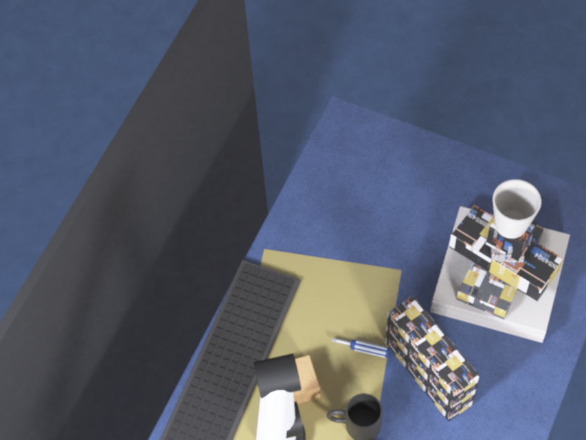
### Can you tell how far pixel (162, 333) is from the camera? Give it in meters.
2.98

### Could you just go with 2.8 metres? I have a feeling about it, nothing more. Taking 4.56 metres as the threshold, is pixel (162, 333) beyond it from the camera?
no

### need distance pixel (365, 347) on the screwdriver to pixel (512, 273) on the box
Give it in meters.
0.33

